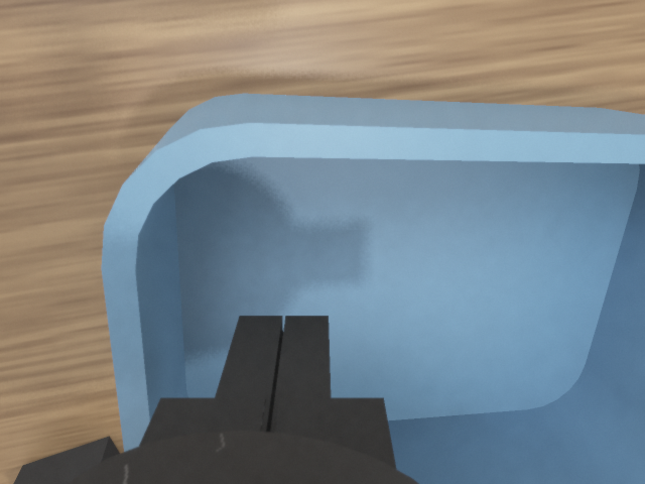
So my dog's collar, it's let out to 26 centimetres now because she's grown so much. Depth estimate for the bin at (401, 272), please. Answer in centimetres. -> Around 20.4 centimetres
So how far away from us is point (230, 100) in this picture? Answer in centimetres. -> Around 15.1 centimetres
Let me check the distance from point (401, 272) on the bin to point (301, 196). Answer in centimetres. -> Around 5.5 centimetres
